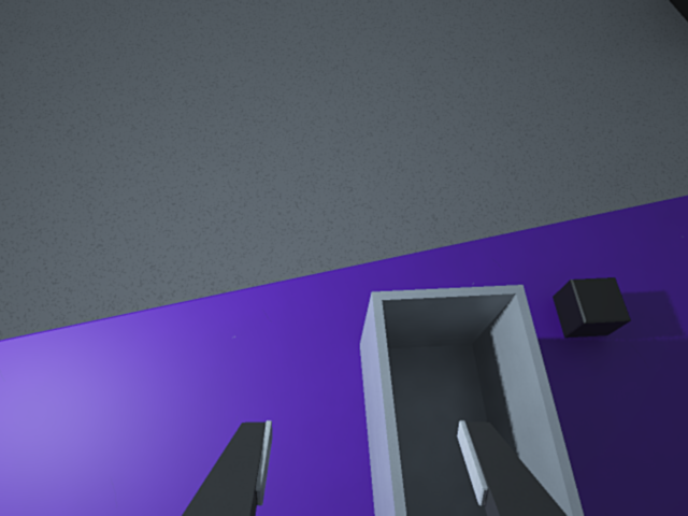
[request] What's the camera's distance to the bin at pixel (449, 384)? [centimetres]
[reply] 29.9 cm
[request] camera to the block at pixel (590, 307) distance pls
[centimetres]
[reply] 29.9 cm
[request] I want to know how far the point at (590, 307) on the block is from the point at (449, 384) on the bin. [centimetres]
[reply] 9.7 cm
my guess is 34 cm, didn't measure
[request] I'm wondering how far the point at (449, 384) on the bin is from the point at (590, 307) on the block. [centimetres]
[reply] 9.7 cm
